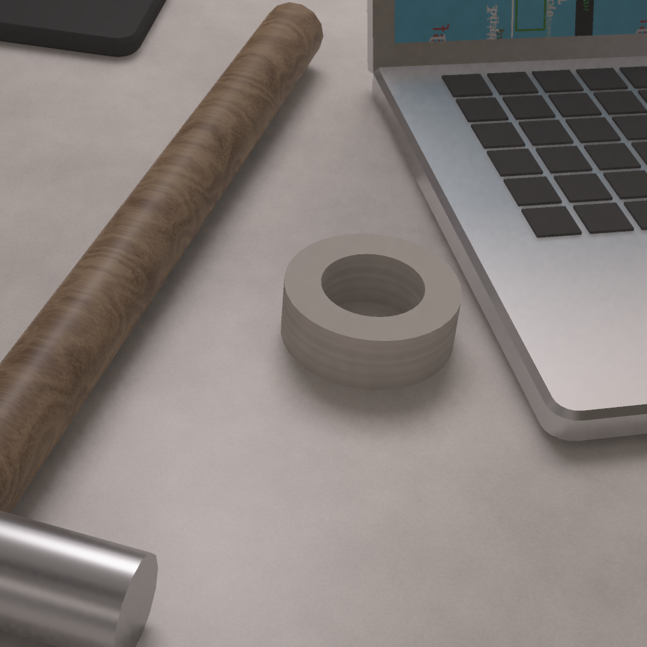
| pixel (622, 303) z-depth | 431 mm |
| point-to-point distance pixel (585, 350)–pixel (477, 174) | 99 mm |
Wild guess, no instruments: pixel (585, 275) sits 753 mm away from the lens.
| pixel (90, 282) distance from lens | 397 mm |
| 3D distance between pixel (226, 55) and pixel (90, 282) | 198 mm |
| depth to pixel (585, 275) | 442 mm |
